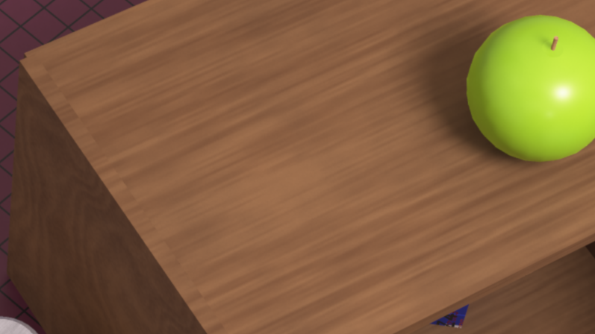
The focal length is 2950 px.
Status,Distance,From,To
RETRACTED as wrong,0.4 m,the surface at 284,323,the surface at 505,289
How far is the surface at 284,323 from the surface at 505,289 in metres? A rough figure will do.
0.3 m.
